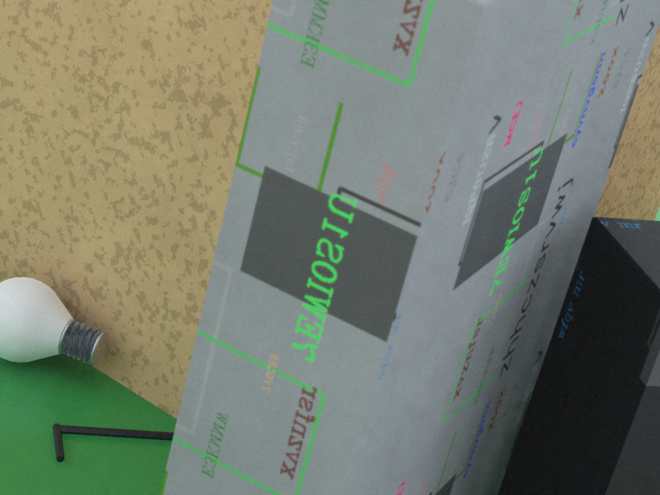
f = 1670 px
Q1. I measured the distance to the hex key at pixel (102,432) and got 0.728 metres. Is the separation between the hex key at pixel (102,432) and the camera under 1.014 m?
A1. yes

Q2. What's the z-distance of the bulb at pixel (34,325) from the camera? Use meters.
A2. 0.744

